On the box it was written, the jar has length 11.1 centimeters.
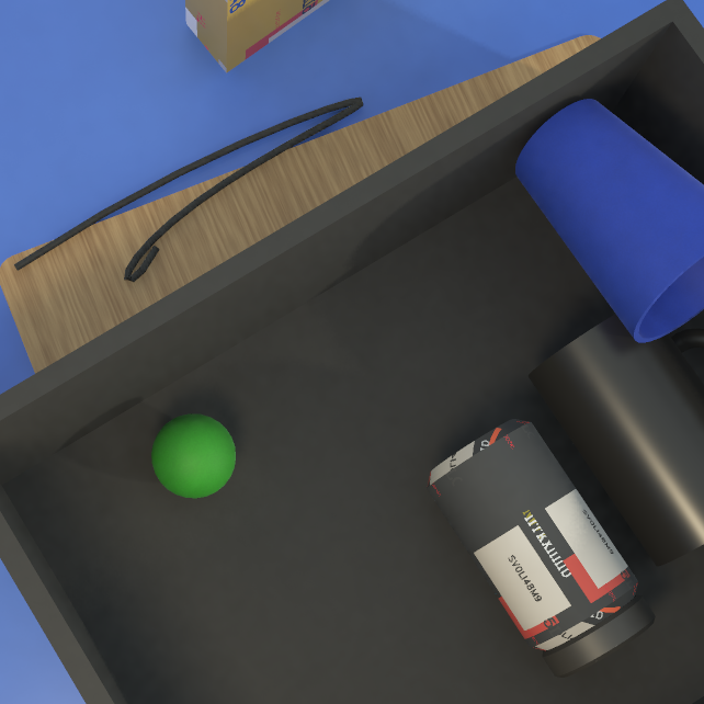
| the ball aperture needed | 3.9 centimeters |
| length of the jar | 11.1 centimeters |
